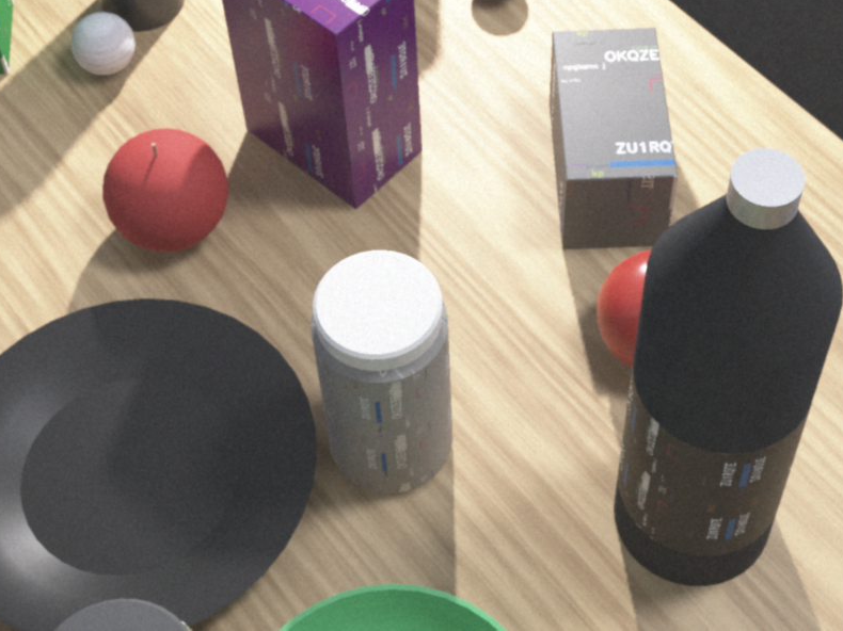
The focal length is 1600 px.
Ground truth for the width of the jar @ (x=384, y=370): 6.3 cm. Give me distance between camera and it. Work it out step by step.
Physical size = 6.3 cm (given)
Edges: (318, 375), (449, 368)
Size in pixels = sqrt((449 - 318)**2 + (375 - 368)**2) = 131 px
Distance from the camera = focal length * physical size / size in pixels = 1600 * 6.3 / 131 = 76.9 cm
